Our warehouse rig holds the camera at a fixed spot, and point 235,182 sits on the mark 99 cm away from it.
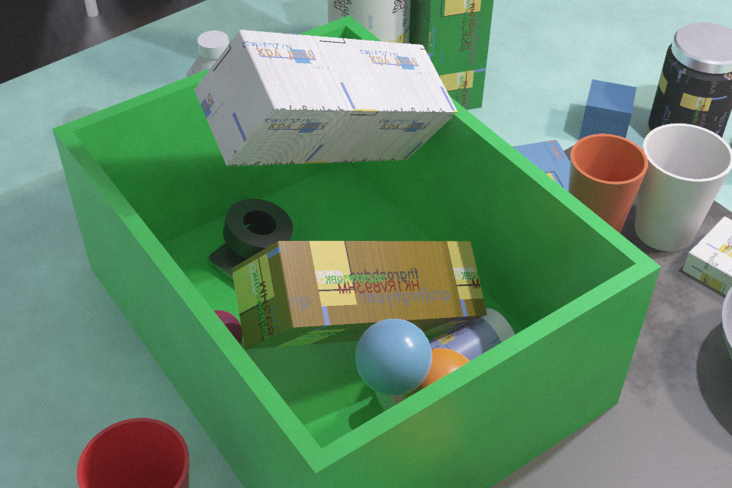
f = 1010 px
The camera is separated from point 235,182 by 99 cm.
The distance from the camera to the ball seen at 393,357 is 72 cm.
